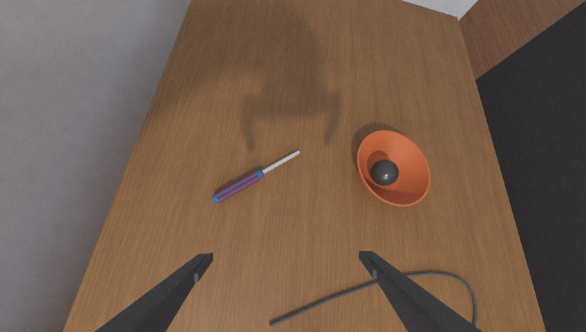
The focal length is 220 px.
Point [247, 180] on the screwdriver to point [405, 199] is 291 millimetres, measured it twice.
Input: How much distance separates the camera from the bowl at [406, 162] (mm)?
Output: 442
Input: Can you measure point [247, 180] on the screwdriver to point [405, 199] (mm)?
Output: 291
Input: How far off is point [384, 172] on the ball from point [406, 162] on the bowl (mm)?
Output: 95
